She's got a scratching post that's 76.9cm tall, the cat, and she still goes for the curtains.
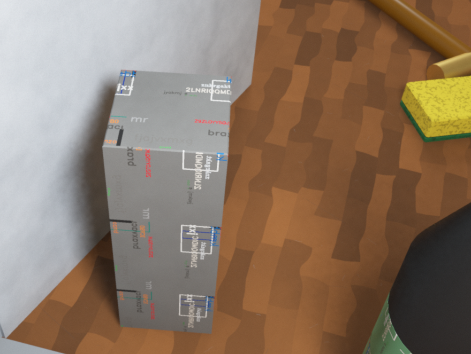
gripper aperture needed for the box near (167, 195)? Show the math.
Depth ≈ 39.8 cm
Endpoints: (107, 197), (222, 205)
Size in pixels = √((222 − 107)² + (205 − 197)²) = 115 px
Focal length ≈ 640 px
Real size = depth × size in pixels ÷ focal length = 39.8 × 115 ÷ 640 = 7.2 cm
